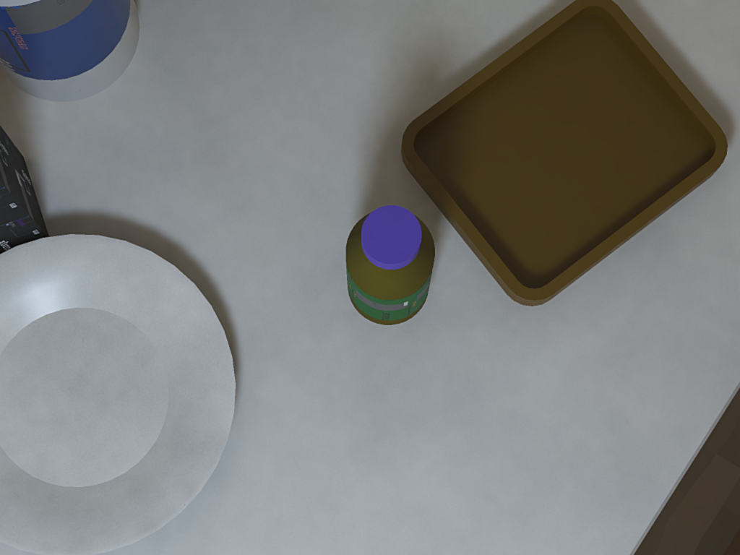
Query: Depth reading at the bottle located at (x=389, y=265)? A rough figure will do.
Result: Around 83 cm
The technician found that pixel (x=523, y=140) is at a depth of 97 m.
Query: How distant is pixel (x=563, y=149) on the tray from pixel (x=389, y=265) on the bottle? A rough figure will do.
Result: Around 18 cm
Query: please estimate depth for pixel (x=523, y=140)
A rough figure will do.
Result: About 97 cm, going by the photo. Is 97 m a typo?
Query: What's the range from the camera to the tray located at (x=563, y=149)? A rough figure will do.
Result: Around 97 cm
